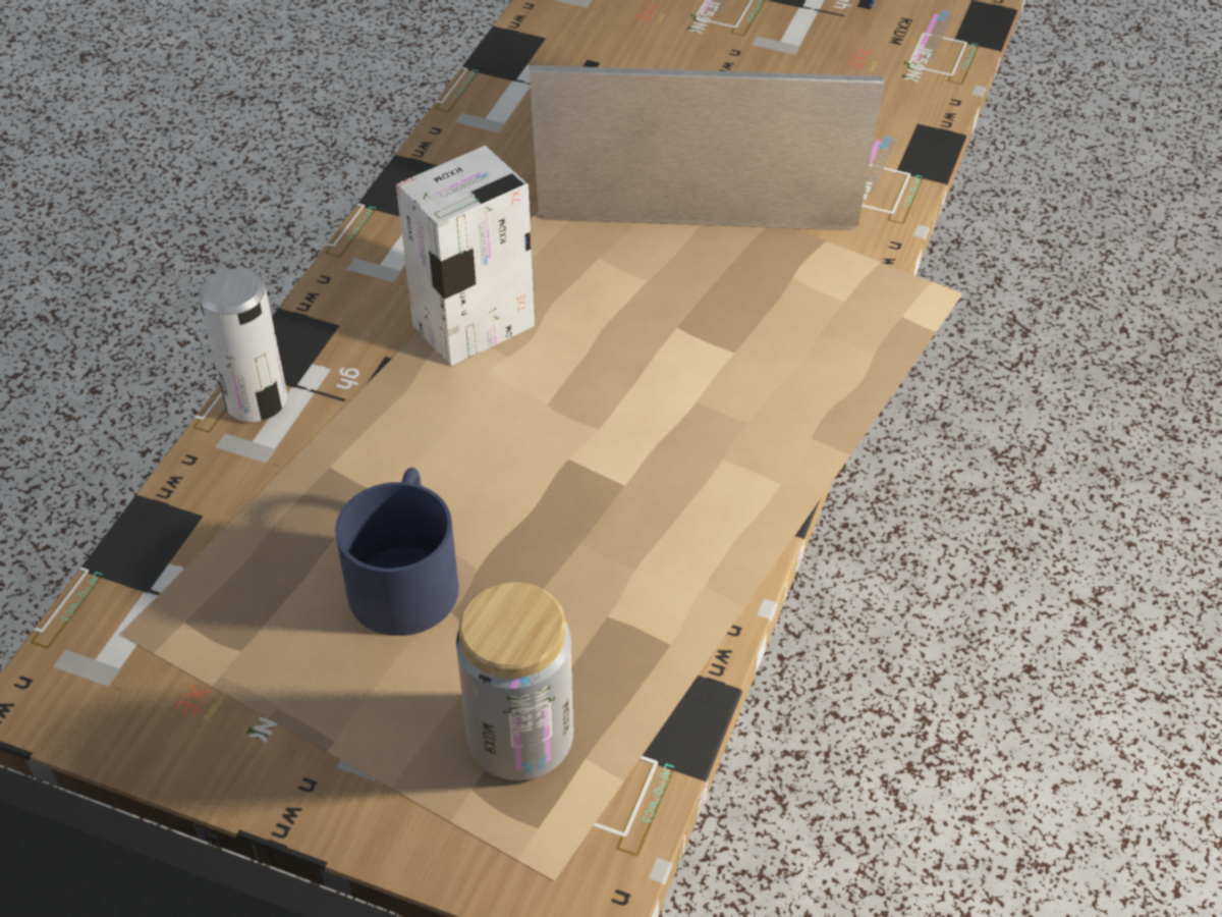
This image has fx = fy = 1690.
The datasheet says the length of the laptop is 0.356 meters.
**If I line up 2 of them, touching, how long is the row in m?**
0.712

